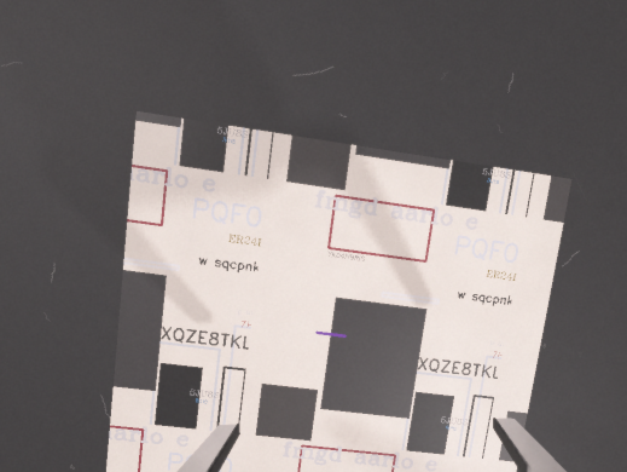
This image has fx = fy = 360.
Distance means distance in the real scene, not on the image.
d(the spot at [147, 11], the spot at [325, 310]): 15.8 cm
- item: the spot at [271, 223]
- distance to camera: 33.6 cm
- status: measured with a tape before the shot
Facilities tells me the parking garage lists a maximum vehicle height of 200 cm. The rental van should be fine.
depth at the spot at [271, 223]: 33.6 cm
